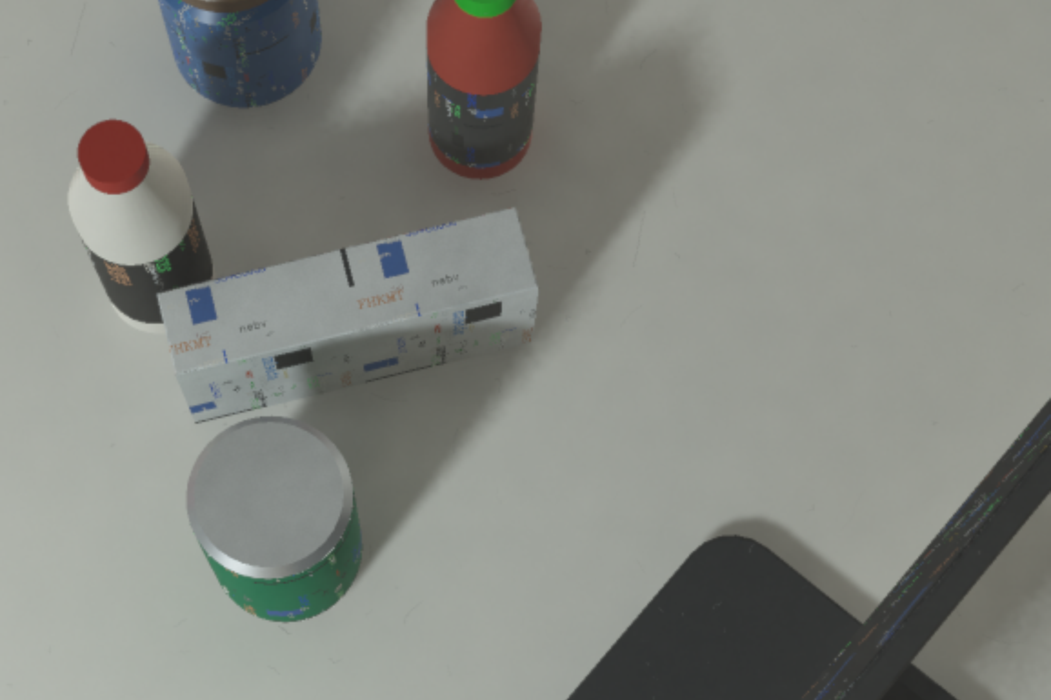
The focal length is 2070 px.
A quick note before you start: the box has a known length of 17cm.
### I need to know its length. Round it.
17cm.

